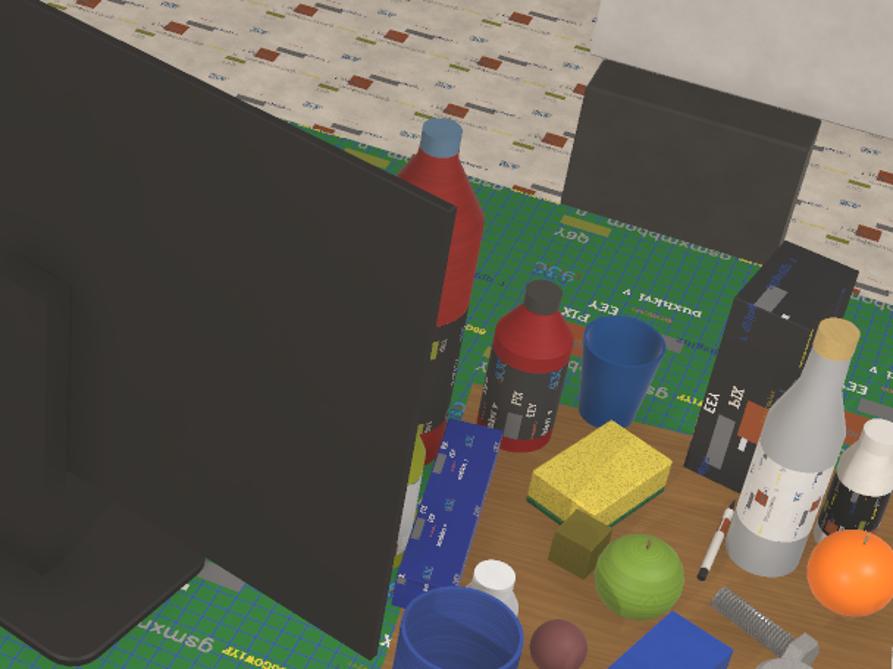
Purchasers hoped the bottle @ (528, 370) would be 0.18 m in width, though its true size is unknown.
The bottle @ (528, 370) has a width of 0.06 m.
